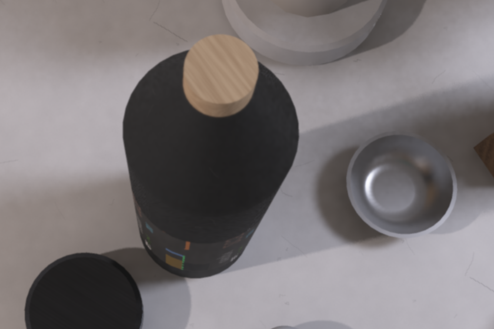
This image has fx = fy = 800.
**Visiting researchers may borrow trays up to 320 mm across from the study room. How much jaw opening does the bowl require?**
83 mm

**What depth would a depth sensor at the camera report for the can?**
571 mm

